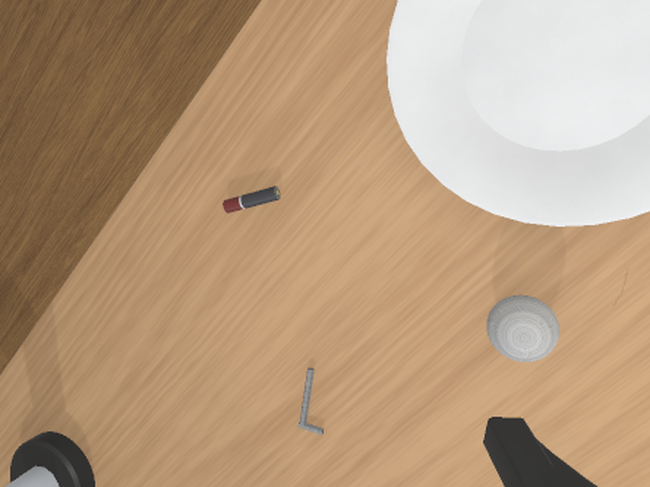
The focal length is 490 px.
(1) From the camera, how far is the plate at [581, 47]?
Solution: The plate at [581, 47] sits about 29.3 cm away.
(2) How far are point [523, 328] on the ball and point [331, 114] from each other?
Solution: approx 18.3 cm
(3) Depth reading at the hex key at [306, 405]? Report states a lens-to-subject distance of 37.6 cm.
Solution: From what you told me, 37.6 cm.
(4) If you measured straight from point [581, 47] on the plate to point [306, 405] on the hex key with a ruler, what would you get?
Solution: It comes to 29.8 cm.
